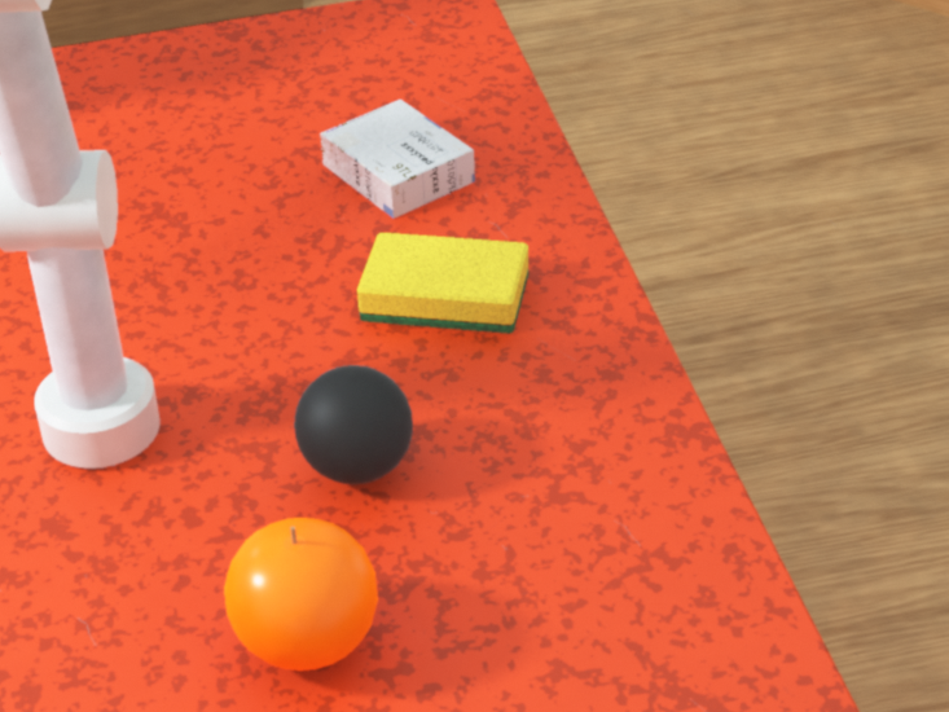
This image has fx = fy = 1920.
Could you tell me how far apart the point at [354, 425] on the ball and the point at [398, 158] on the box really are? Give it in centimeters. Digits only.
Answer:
30.5
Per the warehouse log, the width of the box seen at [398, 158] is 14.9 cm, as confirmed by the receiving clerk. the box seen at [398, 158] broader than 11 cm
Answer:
Yes
